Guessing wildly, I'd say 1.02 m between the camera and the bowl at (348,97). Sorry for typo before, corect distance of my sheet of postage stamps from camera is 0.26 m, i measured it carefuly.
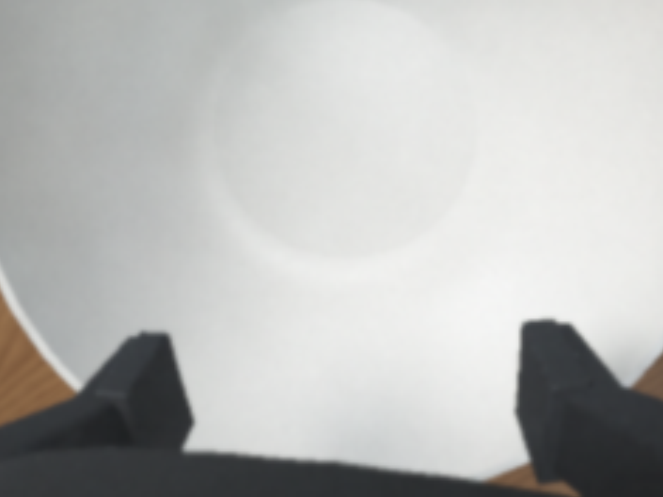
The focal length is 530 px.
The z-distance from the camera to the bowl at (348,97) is 0.12 m.
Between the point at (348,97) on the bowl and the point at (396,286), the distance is 0.05 m.
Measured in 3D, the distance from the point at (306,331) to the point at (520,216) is 0.06 m.
